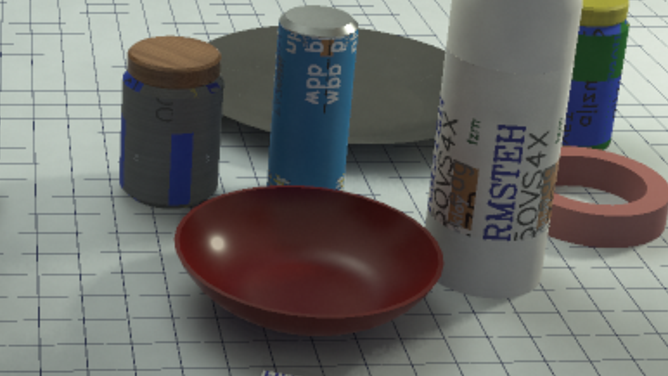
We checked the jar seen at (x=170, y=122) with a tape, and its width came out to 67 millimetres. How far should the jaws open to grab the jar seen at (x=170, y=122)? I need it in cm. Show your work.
Real span ~ 6.7 cm (given)
Answer: 6.7 cm
